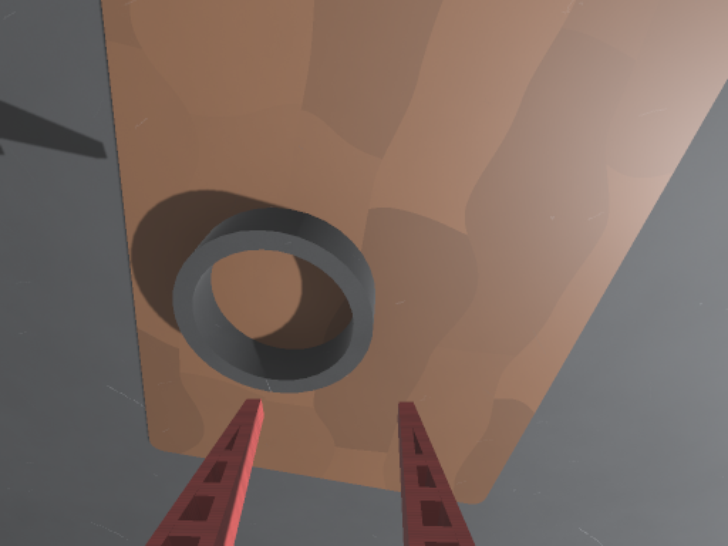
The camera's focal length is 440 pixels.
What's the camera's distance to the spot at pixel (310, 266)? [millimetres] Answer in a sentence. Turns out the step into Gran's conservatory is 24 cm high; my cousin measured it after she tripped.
The depth is 217 mm.
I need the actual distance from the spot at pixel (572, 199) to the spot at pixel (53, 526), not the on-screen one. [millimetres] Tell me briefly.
roughly 460 mm
